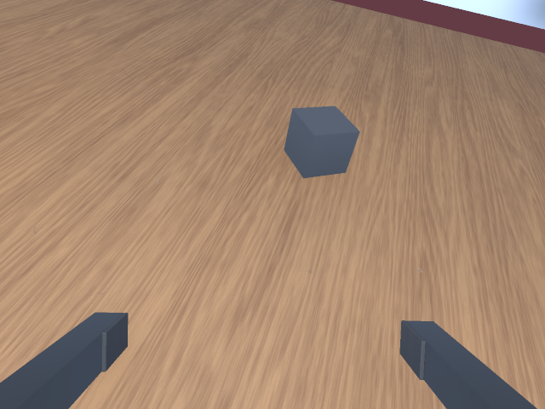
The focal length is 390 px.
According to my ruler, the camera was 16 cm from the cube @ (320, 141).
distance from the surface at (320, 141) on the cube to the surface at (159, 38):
16.4 cm
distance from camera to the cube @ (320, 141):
16 cm
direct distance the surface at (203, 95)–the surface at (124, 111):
4.4 cm
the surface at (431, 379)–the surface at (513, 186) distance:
14.4 cm
